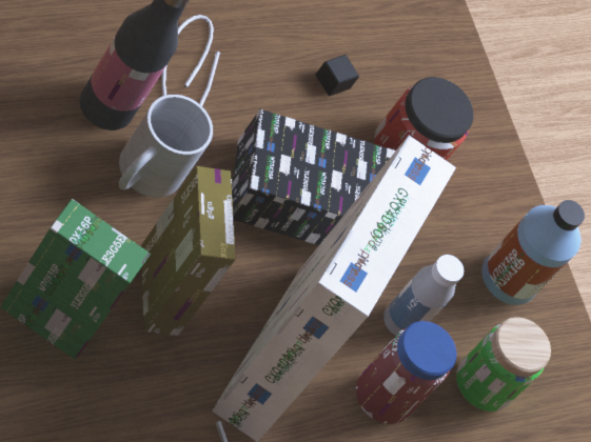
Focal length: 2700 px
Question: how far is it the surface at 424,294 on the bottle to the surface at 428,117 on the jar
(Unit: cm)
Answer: 21 centimetres

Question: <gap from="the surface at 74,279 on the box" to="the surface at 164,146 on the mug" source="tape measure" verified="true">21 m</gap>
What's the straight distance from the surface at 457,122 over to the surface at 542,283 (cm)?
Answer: 19 centimetres

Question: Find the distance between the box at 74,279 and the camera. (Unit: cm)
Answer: 257 centimetres

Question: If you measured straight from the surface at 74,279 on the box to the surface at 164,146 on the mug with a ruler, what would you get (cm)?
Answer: It looks closer to 21 centimetres, so I'd double-check that 21 m.

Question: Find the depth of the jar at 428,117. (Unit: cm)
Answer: 286 centimetres

